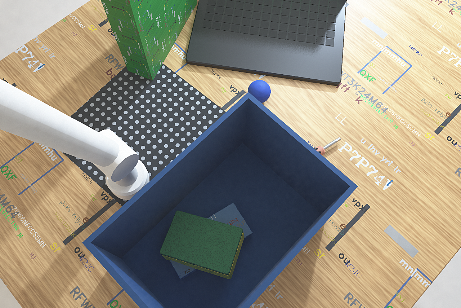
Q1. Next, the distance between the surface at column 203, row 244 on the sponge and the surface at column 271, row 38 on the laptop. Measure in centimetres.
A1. 43.1 cm or so.

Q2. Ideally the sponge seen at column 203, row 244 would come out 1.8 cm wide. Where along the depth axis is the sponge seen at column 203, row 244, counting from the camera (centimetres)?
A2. About 62.1 cm from the camera.

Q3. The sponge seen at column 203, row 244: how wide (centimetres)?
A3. I'd put it at 7.6 cm.

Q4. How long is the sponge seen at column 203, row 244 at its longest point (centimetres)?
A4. 11.6 cm end to end.

